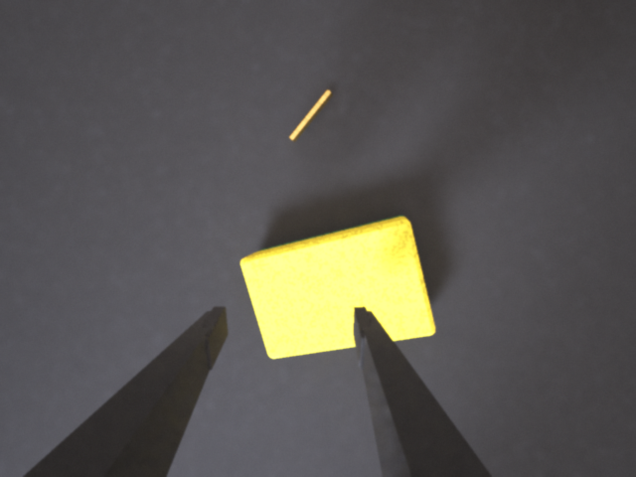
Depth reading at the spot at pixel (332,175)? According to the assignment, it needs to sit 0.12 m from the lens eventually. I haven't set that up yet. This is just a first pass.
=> 0.164 m
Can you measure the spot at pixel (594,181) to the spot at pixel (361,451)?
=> 0.198 m
